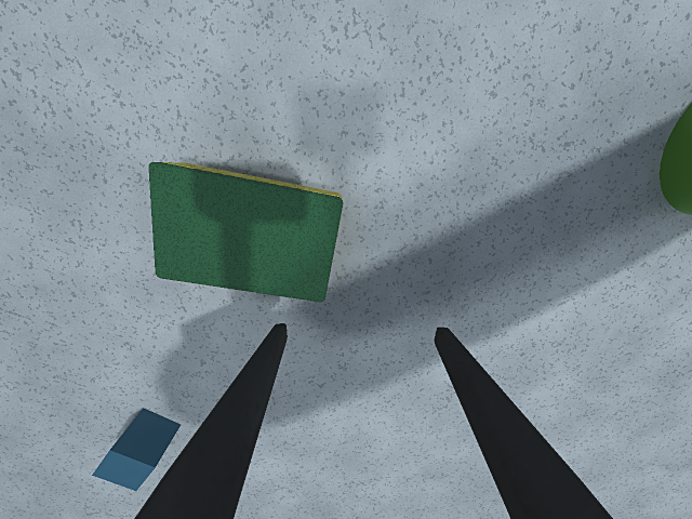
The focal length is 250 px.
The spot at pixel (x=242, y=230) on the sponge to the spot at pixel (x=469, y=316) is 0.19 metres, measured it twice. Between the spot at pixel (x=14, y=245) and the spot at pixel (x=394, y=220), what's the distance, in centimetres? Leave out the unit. 27.1
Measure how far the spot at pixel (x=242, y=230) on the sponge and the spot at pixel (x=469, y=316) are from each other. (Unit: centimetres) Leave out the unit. 19
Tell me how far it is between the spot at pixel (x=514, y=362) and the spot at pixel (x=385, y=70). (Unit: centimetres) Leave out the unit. 26.1
